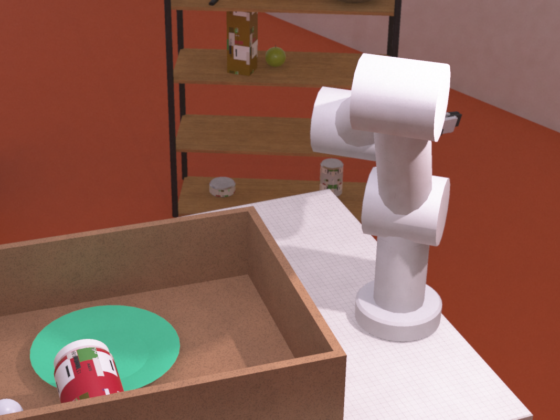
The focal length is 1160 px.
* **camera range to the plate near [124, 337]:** 1.69 m
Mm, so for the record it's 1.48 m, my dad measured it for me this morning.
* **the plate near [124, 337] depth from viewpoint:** 1.48 m
